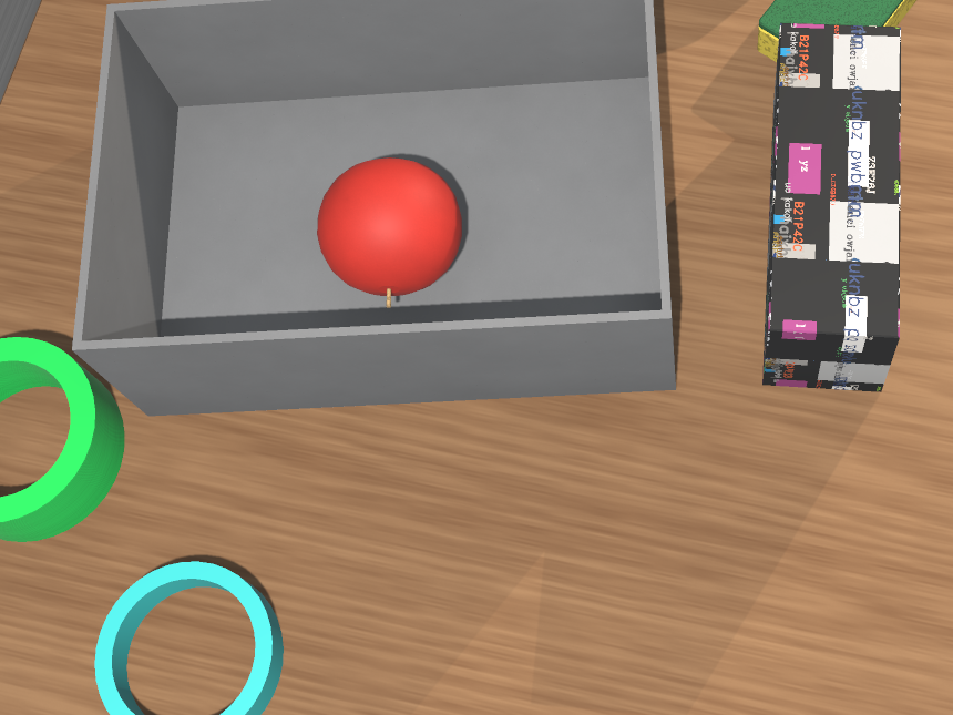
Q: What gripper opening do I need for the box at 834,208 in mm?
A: About 66 millimeters.
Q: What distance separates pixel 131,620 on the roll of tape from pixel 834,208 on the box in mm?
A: Roughly 430 millimeters.
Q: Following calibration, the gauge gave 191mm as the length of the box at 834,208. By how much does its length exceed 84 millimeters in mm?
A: It works out to 107 millimeters.
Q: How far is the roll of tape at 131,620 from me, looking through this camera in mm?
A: The camera is 824 millimeters from the roll of tape at 131,620.
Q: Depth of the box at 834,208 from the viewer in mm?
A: Depth: 799 millimeters.
